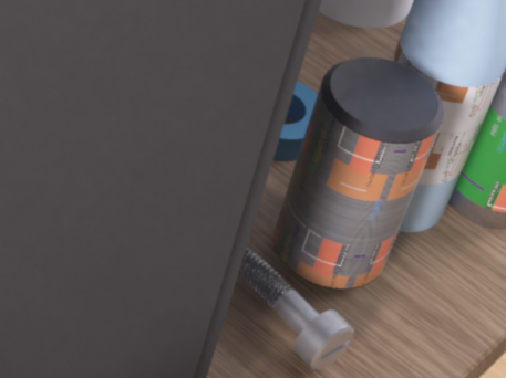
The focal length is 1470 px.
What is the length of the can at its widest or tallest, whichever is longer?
~13.2 centimeters
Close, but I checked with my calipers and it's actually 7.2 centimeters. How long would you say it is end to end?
7.2 centimeters
